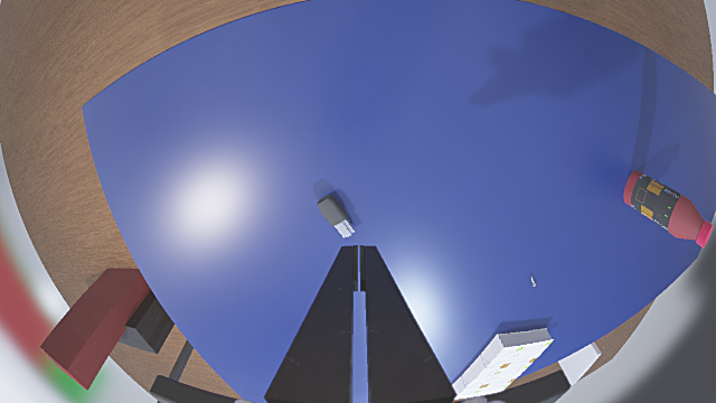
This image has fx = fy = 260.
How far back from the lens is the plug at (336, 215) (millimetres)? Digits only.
210

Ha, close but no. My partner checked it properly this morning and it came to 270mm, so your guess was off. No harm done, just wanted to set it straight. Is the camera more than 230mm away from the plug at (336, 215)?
Yes.

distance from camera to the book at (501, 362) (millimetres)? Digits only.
391

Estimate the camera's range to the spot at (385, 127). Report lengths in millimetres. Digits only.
248

